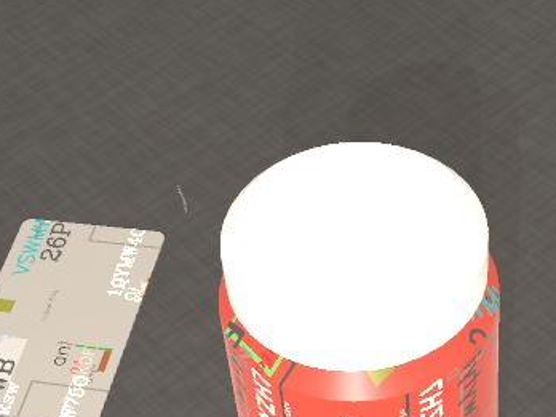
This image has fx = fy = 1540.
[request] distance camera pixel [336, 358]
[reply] Approx. 31.9cm
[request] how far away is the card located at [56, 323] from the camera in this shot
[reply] Approx. 52cm
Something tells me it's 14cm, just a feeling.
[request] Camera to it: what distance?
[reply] Approx. 52cm
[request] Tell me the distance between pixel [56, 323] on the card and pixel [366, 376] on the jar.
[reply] Approx. 21.6cm
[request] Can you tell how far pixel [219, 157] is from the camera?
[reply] Approx. 57.1cm
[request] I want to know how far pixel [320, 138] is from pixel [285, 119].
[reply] Approx. 1.8cm
